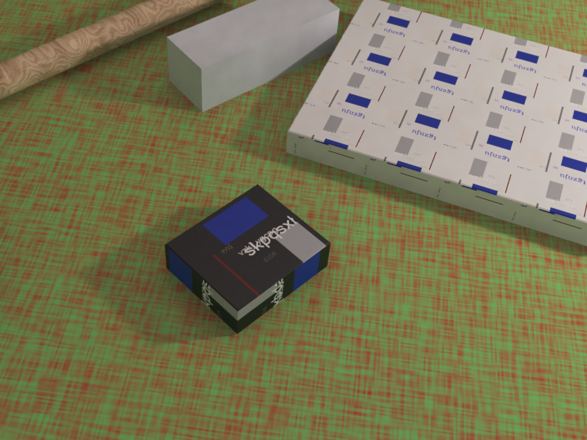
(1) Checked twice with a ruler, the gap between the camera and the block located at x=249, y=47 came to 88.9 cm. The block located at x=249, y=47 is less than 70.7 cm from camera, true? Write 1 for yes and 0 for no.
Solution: 0
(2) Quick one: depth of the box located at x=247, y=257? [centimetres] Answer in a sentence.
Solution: The box located at x=247, y=257 is at a depth of 73.6 cm.
